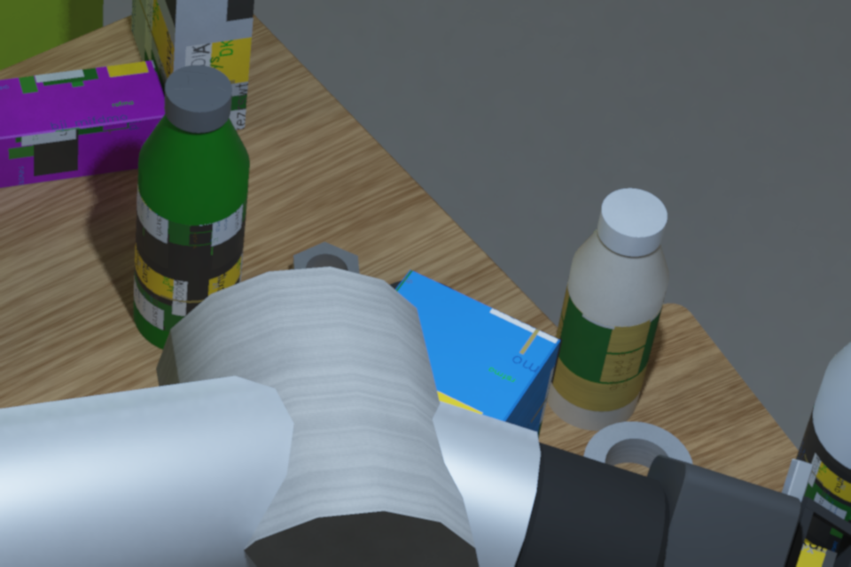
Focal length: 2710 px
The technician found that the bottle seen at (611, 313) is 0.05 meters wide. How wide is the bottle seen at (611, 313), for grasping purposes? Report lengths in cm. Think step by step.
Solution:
Real size ≈ 5.0 cm (from the question)
No estimate is needed, so the answer is 5.0 cm.
